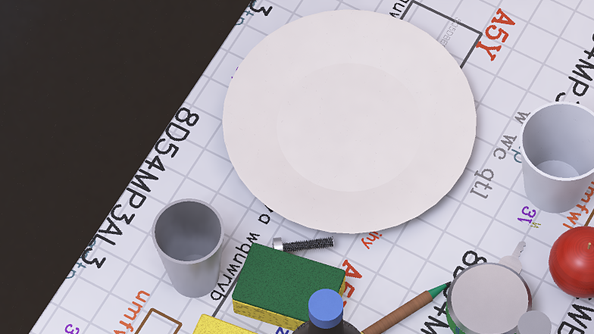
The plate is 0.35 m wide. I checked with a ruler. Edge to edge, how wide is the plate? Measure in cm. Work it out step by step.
Actual size = 35.0 cm (given)
So the width is 35.0 cm.
